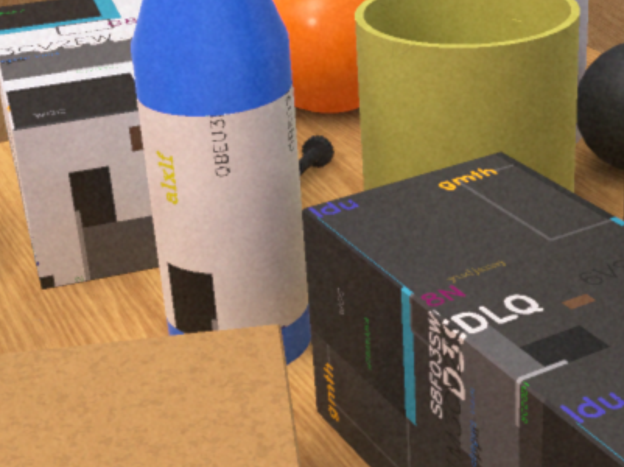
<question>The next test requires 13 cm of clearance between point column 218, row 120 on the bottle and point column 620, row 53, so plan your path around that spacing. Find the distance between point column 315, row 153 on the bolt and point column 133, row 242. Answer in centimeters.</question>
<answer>11</answer>
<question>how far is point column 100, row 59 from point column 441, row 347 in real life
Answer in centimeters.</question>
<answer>25.7</answer>
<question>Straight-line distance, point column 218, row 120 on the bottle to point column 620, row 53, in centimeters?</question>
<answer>21.7</answer>
